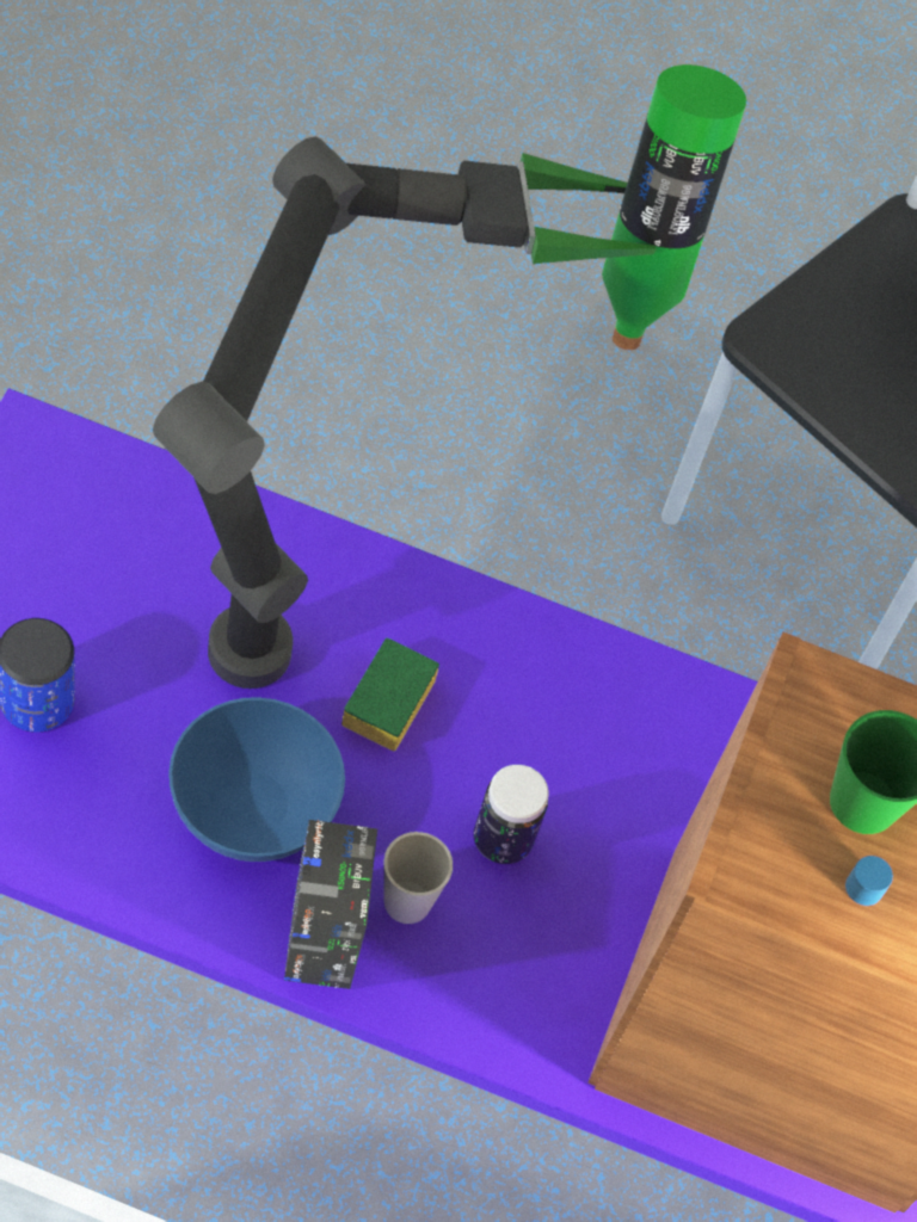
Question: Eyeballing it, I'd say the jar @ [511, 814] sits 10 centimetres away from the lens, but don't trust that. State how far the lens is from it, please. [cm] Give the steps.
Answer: Physical size ≈ 6.0 cm
Edges: (481, 804), (540, 824)
Size in pixels = sqrt((540 - 481)^2 + (824 - 804)^2) = 62 px
Focal length ≈ 2590 px
Depth = focal length * physical size / size in pixels = 2590 * 6.0 / 62 = 250.6 cm
